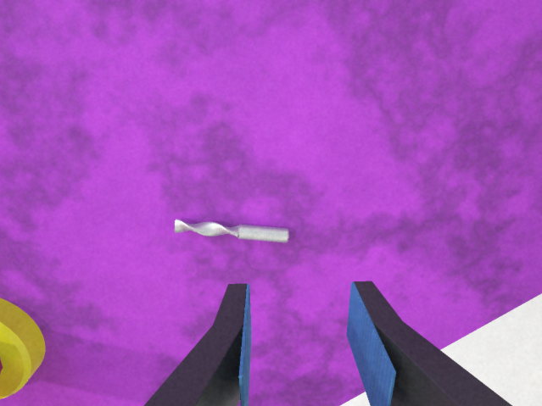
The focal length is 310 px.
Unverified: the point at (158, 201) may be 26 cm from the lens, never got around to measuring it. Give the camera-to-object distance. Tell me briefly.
Maybe 21.5 cm.
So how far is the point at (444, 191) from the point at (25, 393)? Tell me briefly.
~37.7 cm
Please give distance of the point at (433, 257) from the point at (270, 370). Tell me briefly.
16.6 cm or so.
